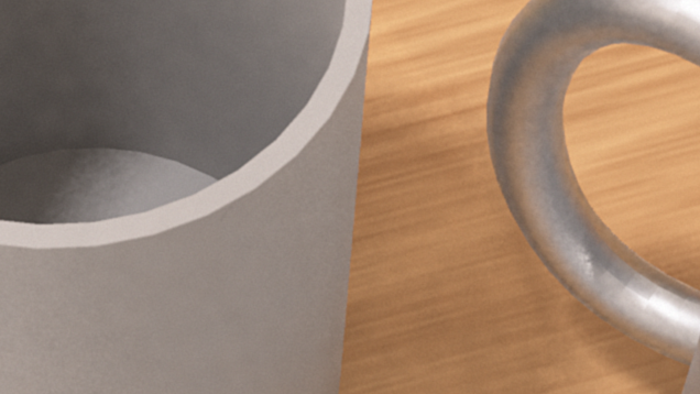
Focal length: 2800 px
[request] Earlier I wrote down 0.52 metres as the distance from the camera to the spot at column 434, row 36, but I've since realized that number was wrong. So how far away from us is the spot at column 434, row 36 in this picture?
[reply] About 0.434 metres
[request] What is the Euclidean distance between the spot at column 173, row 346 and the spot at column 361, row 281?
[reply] About 0.085 metres
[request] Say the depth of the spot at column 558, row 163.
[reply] About 0.367 metres
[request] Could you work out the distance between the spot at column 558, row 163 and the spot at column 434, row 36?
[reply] About 0.072 metres
